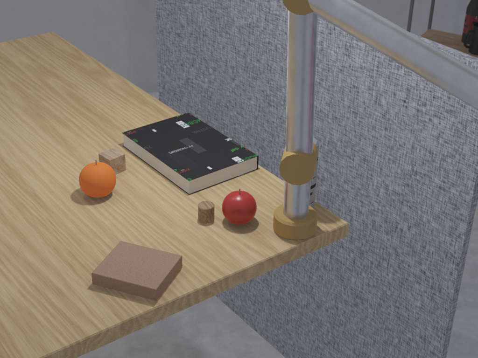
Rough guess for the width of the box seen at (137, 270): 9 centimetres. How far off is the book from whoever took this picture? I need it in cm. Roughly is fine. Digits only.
156
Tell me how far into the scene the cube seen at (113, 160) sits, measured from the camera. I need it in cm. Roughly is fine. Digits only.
152
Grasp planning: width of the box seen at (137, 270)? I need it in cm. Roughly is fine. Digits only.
12
